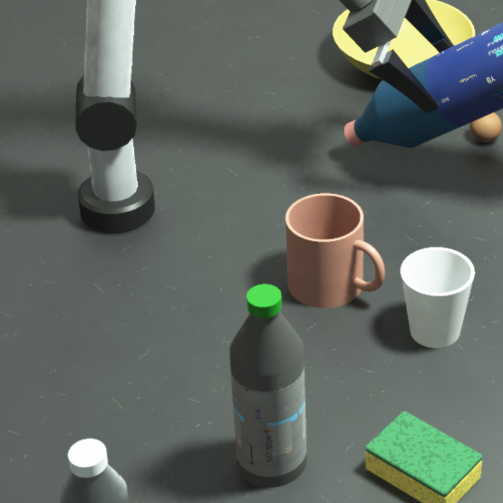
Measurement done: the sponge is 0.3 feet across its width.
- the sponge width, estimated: 0.3 feet
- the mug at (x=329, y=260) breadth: 0.4 feet
